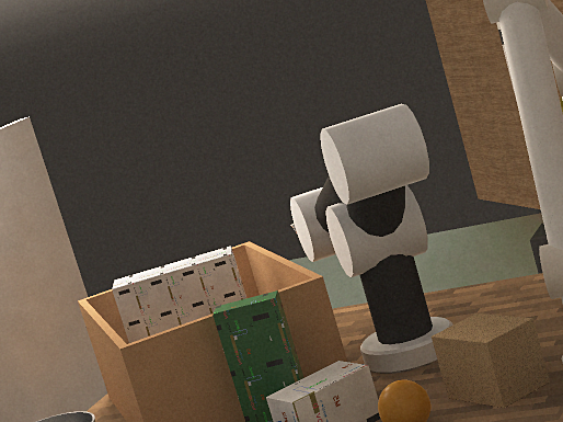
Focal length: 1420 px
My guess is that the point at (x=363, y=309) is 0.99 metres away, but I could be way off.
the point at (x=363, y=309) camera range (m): 2.41
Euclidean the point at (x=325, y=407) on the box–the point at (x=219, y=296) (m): 0.41
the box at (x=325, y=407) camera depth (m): 1.82
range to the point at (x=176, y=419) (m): 1.95
